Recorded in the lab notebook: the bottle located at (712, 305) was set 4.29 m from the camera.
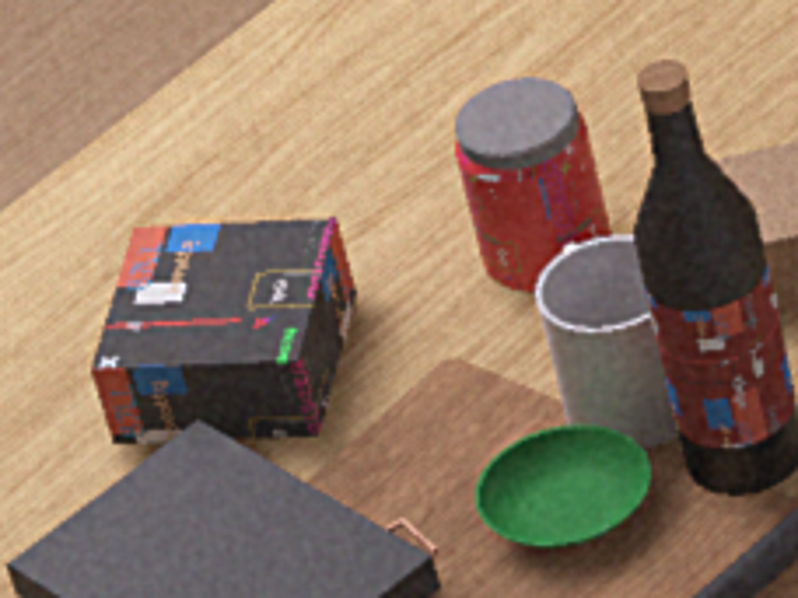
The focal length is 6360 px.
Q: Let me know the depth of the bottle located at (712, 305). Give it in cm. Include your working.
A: Depth = 429.0 cm (your figure)
There's nothing to calculate: the depth is 429.0 cm.
